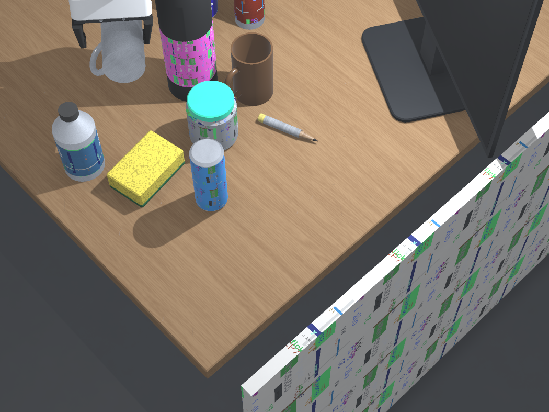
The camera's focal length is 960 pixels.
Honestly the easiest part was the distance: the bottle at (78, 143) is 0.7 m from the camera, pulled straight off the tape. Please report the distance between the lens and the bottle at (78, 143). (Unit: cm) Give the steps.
Distance = 70.0 cm (as stated)
There's nothing to calculate: the depth is 70.0 cm.
